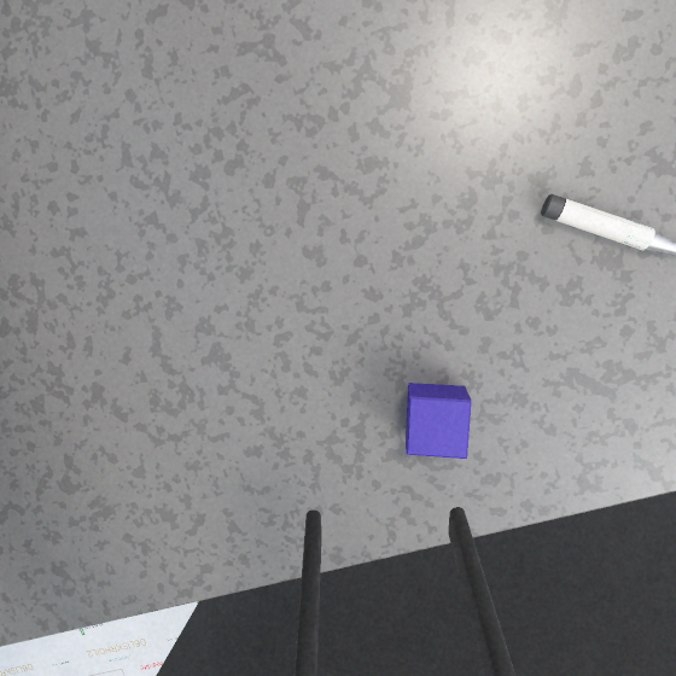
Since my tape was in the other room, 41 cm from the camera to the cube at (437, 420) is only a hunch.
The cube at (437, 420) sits 36.2 cm from the camera.
